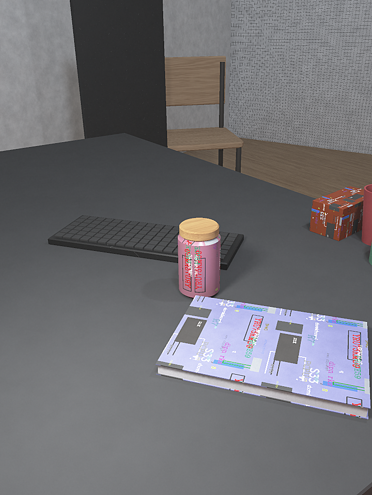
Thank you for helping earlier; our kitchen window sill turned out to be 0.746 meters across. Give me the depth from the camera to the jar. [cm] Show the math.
Physical size: about 11.8 cm
Edges: (199, 218), (199, 295)
Apparent size = 295 - 218 = 77 px
Focal length: about 470 px
Distance from the camera = focal length * physical size / apparent size = 470 * 11.8 / 77 = 72.0 cm
